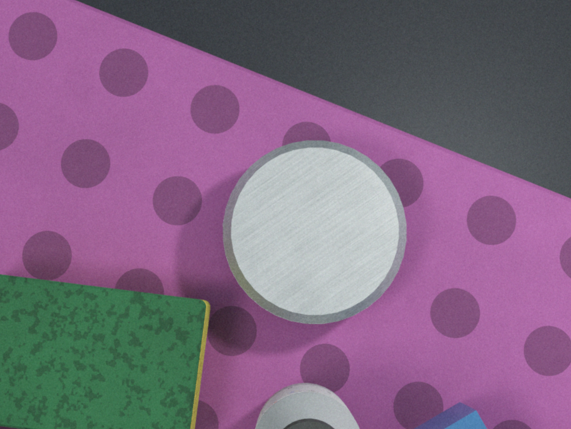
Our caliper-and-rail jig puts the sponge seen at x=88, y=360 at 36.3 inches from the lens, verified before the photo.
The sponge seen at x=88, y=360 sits 36.3 inches from the camera.
